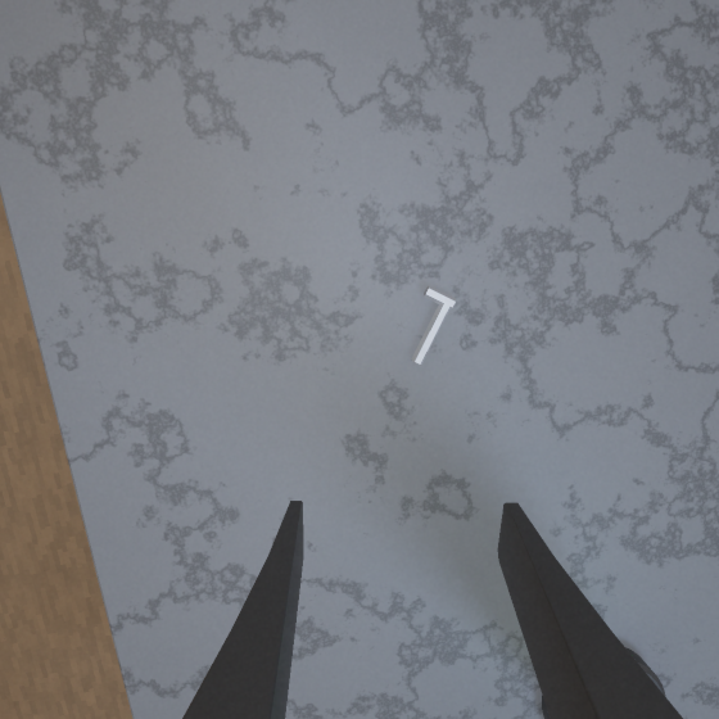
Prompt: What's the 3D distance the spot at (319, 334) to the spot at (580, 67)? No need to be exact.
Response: 0.24 m

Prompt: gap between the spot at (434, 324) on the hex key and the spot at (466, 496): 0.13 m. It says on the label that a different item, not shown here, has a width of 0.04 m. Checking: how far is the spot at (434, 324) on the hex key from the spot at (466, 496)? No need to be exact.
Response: 0.13 m

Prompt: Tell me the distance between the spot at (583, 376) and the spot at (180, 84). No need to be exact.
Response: 0.33 m

